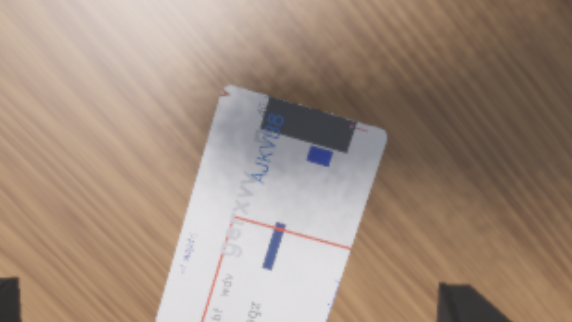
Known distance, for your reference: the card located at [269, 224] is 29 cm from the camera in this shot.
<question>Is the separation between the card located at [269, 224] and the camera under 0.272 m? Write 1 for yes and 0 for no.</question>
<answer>0</answer>
